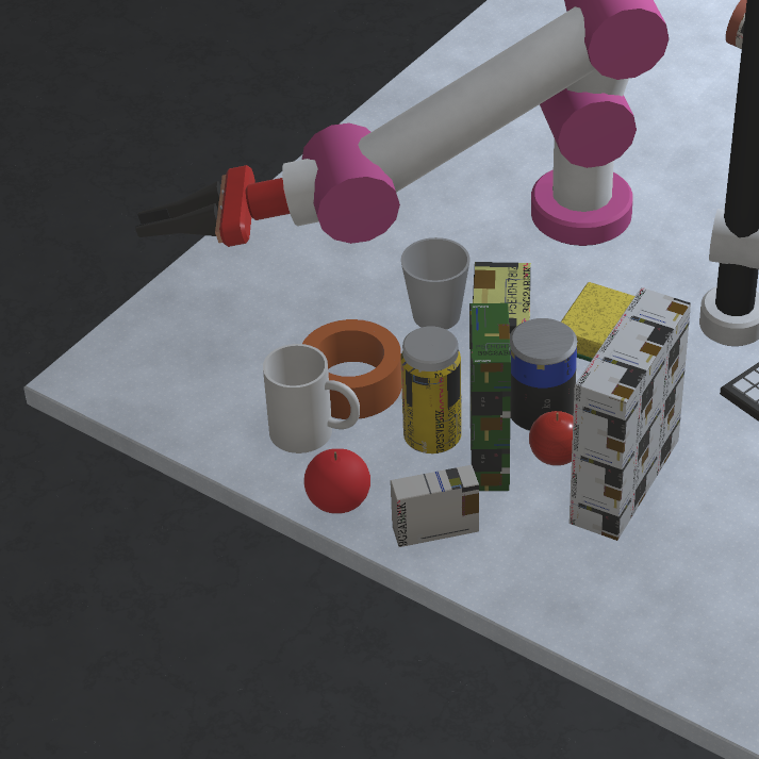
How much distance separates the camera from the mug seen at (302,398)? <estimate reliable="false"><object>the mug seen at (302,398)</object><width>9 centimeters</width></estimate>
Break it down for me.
True size: about 9.5 cm
Edge pixels: (266, 401), (354, 392)
Size in pixels = sqrt((354 - 266)^2 + (401 - 392)^2) = 88 px
Focal length: about 2120 px
Depth = focal length * true size / size in pixels = 2120 * 9.5 / 88 = 228.9 cm
